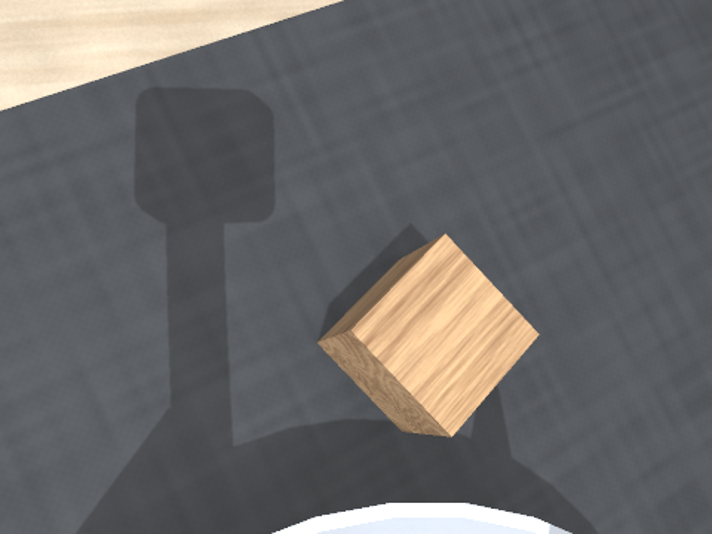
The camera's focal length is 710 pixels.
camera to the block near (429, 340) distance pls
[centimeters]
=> It's about 17.8 centimeters away.
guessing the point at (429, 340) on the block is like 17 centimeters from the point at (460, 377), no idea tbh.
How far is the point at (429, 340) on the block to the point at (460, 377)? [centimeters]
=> Roughly 1.2 centimeters in a straight line.
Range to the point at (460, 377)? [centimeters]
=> I'd estimate 17.9 centimeters.
